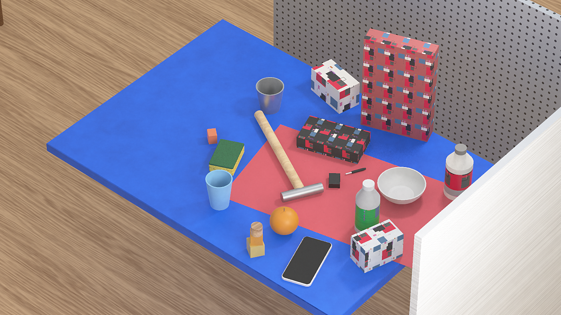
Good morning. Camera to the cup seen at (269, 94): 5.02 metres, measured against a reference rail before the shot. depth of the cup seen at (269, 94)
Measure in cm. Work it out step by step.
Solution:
Distance = 502.0 cm (from the question)
So the depth is 502.0 cm.
